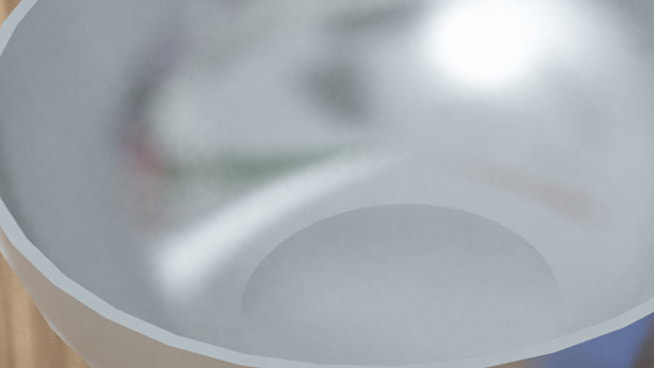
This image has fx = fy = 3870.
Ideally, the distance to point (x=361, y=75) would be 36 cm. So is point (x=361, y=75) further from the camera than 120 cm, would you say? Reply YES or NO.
NO.
